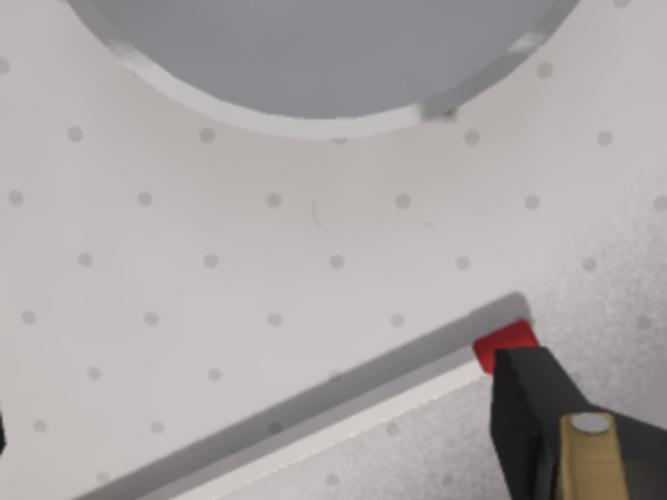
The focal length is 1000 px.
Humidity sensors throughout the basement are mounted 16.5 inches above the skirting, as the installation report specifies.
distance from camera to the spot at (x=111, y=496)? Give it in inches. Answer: 8.1 inches
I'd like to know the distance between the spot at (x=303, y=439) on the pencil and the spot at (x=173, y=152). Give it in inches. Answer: 2.4 inches
